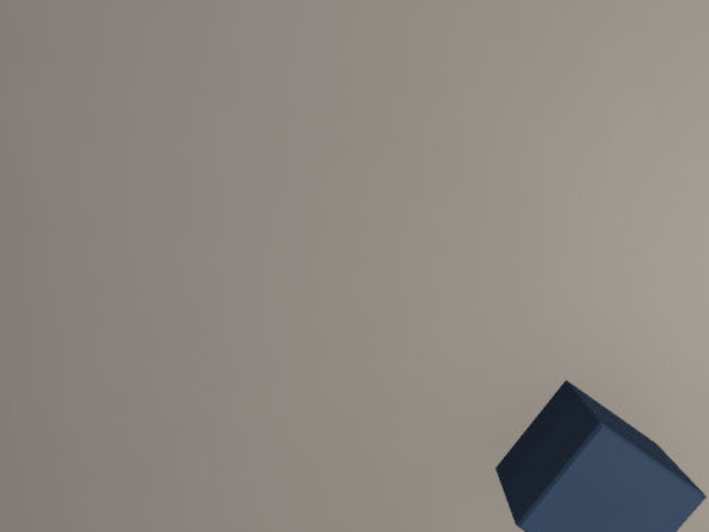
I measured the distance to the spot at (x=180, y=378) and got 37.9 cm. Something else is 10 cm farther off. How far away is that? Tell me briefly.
It works out to 47.9 cm.
